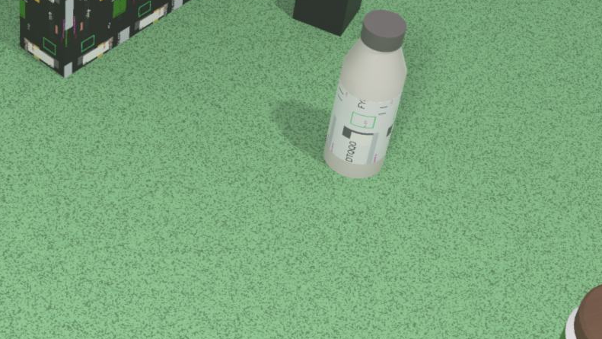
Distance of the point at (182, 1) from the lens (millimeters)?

Around 1101 millimeters

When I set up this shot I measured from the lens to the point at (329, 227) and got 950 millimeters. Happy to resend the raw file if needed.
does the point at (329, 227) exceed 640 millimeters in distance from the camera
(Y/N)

Y

